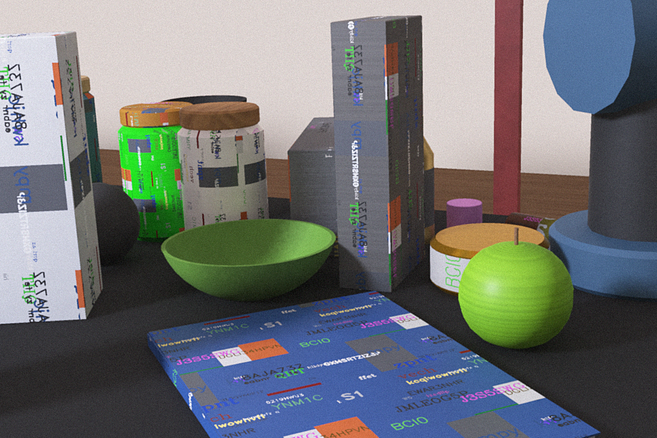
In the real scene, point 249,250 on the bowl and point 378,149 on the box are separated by 15 centimeters, point to point.
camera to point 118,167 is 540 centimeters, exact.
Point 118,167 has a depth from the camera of 540 centimeters.
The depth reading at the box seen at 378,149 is 58 centimeters.
